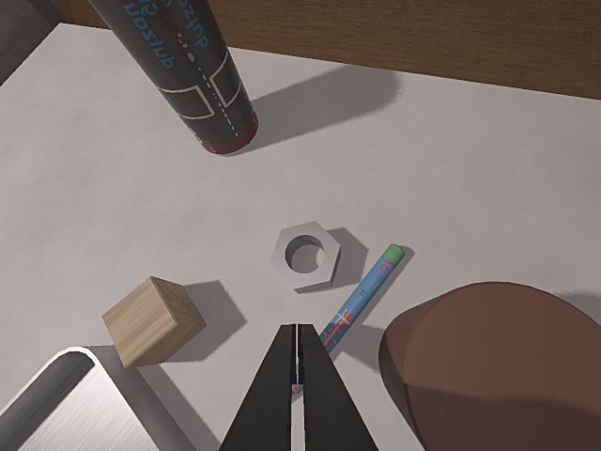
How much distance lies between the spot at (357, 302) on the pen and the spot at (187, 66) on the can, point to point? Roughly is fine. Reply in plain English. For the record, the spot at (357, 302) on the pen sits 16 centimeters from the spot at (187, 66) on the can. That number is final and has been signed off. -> It's 16 centimeters.
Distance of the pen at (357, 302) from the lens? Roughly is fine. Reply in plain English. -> The depth is 16 centimeters.
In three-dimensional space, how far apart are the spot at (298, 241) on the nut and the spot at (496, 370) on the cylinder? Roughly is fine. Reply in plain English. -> I get 12 centimeters.
